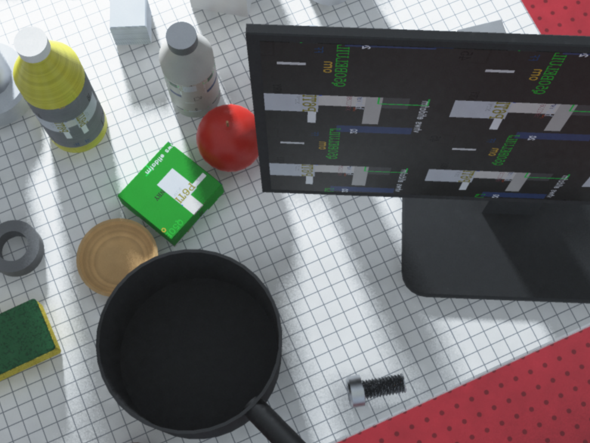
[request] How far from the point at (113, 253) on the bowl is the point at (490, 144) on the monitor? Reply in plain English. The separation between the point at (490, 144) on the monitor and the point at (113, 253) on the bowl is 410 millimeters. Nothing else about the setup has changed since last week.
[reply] The direct distance between the point at (490, 144) on the monitor and the point at (113, 253) on the bowl works out to 410 millimeters.
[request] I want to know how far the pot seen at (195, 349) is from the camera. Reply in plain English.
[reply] In camera coordinates, the pot seen at (195, 349) has a depth of 928 millimeters.
